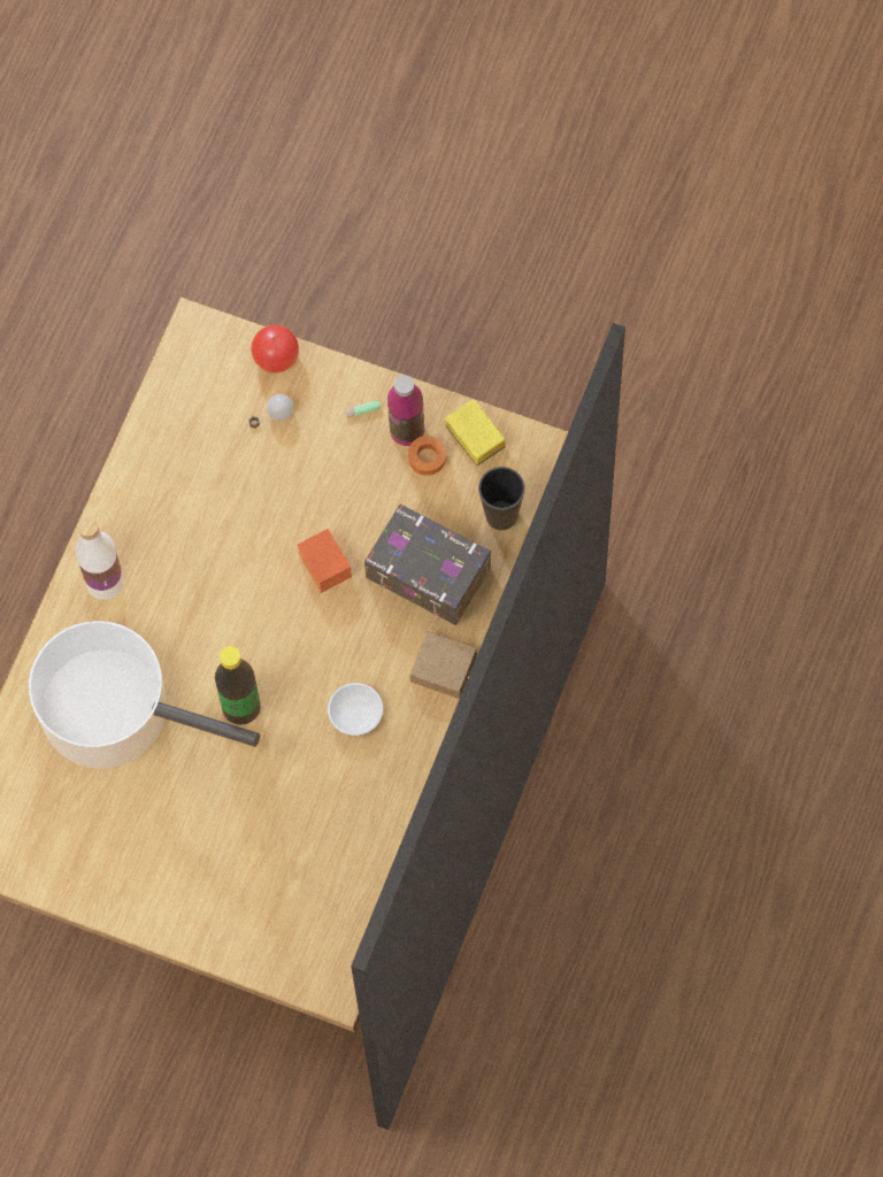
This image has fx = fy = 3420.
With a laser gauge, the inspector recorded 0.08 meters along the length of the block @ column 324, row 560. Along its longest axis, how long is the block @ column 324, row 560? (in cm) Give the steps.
Physical size = 8.0 cm, as given
So the length is 8.0 cm.
